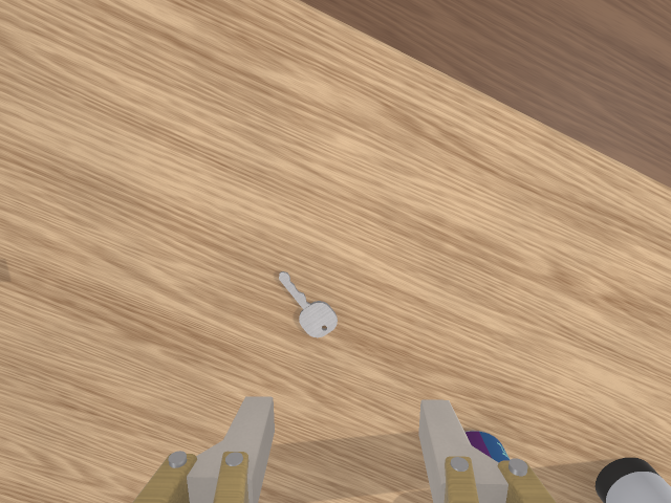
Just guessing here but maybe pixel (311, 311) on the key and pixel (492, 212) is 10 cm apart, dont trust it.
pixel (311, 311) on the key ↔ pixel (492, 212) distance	14 cm
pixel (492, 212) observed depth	30 cm
